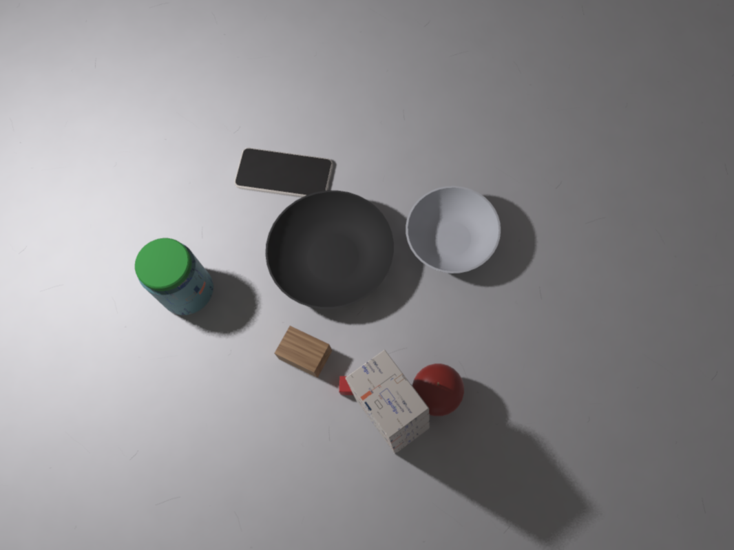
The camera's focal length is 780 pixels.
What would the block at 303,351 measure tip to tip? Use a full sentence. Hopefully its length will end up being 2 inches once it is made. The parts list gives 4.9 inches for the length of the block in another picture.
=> The span of the block at 303,351 along its longest direction is 2.8 inches.
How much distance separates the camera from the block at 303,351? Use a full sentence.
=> In camera coordinates, the block at 303,351 has a depth of 43.8 inches.
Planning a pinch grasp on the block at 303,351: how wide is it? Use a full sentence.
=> The span of the block at 303,351 from edge to edge is 2 inches.
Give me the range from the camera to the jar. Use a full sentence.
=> The camera sees the jar at a depth of 41.8 inches.
